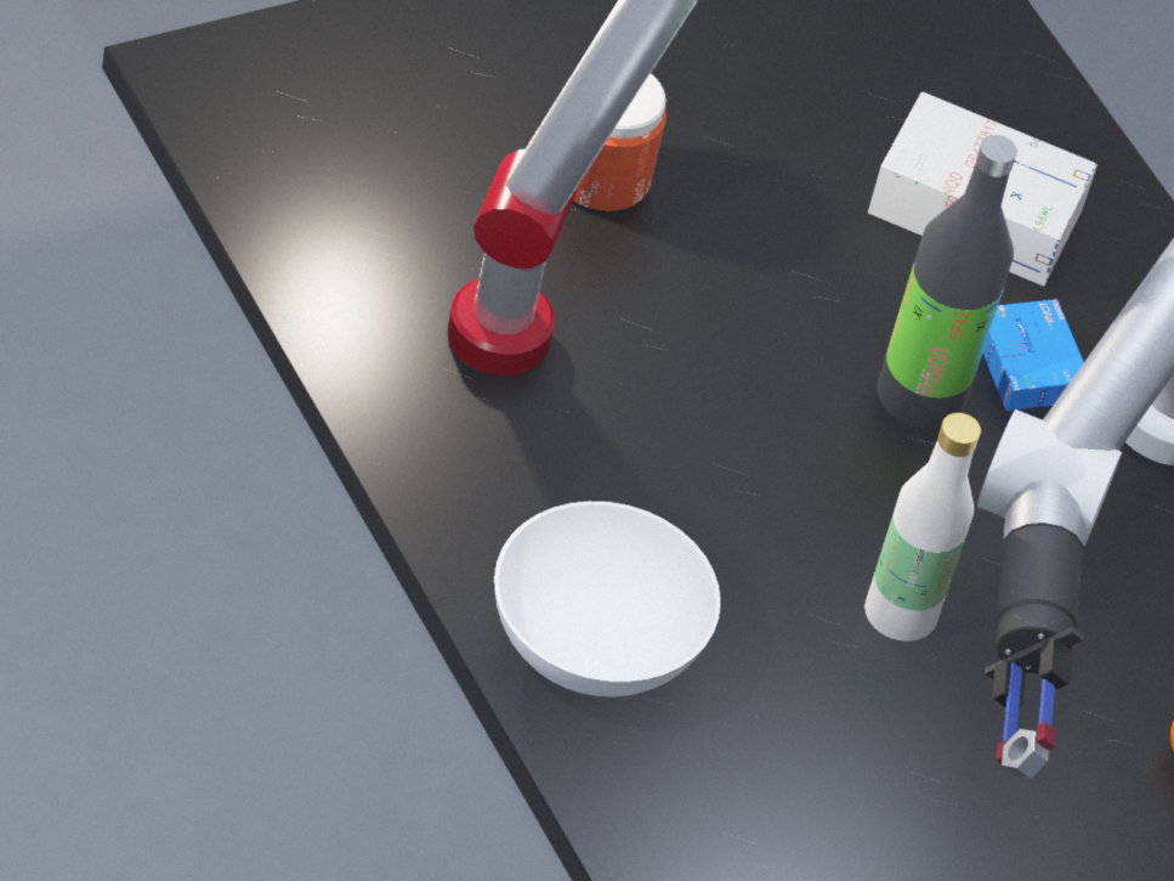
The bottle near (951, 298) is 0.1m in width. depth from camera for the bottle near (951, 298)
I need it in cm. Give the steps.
Real size = 10.0 cm (from the question)
Endpoints: (913, 266), (1000, 294)
Apparent size = √((1000 − 913)² + (294 − 266)²) = 91 px
Focal length ≈ 4810 px
Distance from the camera = focal length × real size ÷ apparent size = 4810 × 10.0 ÷ 91 = 528.6 cm
